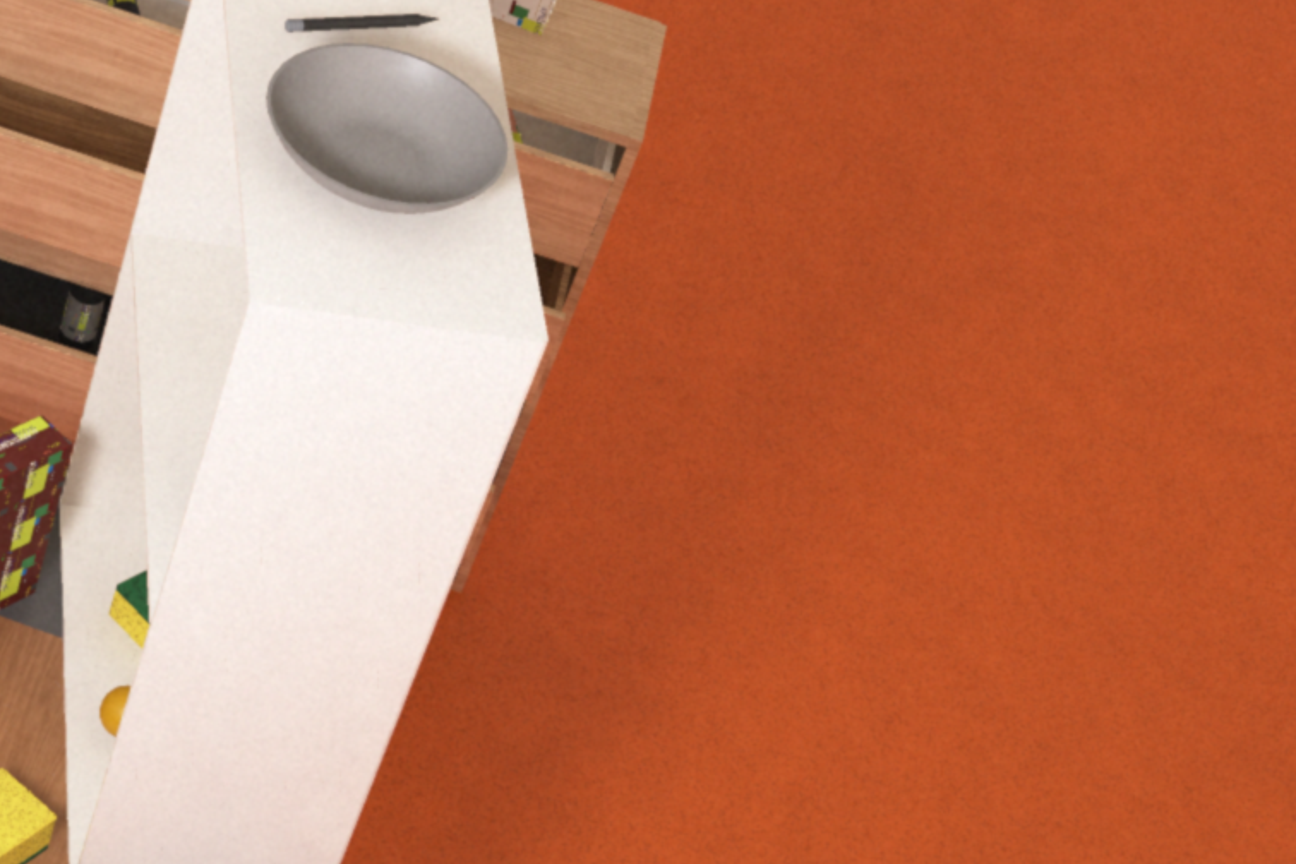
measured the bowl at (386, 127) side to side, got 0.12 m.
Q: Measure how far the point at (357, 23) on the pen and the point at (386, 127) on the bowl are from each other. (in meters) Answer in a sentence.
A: I get 0.08 m.
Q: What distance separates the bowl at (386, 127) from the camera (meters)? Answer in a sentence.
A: That's 1.57 m.
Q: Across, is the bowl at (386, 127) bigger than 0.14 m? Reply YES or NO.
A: NO.
